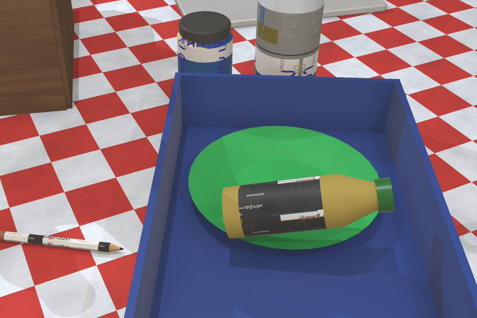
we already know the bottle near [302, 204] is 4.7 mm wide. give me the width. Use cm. That 4.7 mm doesn't fit this picture. I'd estimate 4.7 cm.
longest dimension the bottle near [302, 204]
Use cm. It comes to about 14.8 cm.
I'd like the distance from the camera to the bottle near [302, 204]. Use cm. The camera is 53.4 cm from the bottle near [302, 204].
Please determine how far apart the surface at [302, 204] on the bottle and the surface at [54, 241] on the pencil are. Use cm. About 24.1 cm apart.
